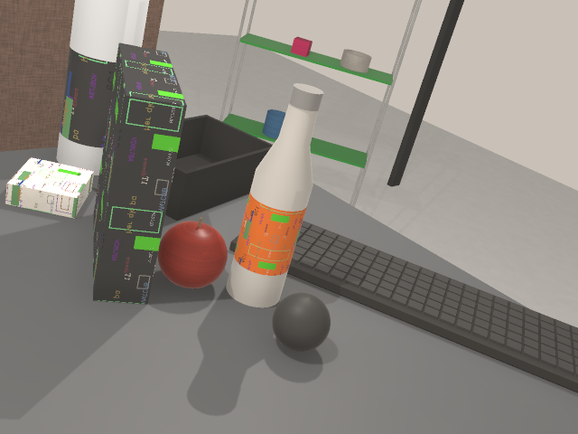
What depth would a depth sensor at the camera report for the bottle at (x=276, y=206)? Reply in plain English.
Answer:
Estimated at 65.1 centimeters.
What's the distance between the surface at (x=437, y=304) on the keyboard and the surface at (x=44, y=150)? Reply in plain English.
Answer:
Approximately 56.4 centimeters.
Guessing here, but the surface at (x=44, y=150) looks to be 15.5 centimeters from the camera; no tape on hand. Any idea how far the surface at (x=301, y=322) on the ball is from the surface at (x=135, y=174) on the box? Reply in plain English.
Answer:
approx 20.1 centimeters
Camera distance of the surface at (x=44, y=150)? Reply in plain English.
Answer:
91.8 centimeters from the camera.
